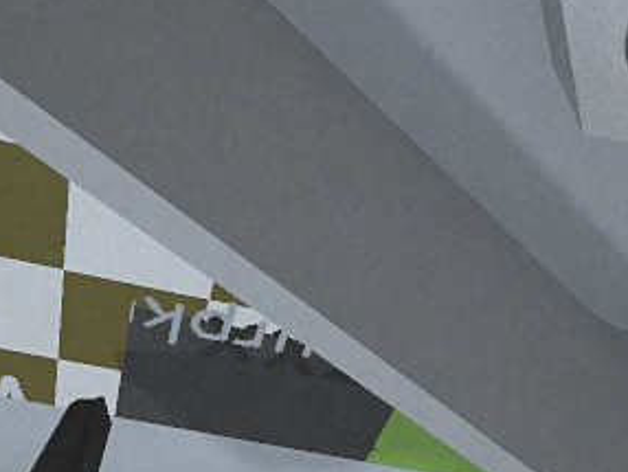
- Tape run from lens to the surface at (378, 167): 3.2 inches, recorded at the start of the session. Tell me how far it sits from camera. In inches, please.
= 3.2
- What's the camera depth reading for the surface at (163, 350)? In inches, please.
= 5.2
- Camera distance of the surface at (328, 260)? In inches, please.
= 2.5
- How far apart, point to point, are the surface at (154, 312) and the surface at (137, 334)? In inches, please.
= 0.3
